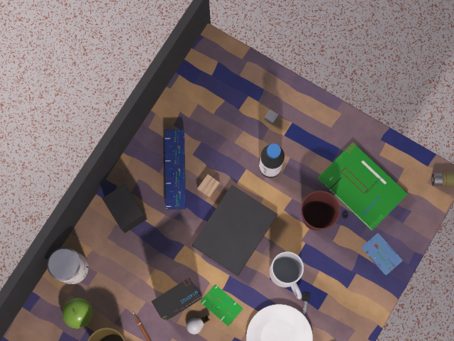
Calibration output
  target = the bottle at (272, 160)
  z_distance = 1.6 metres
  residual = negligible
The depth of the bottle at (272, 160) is 1.6 metres.
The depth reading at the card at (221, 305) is 1.67 metres.
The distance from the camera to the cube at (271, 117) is 1.73 metres.
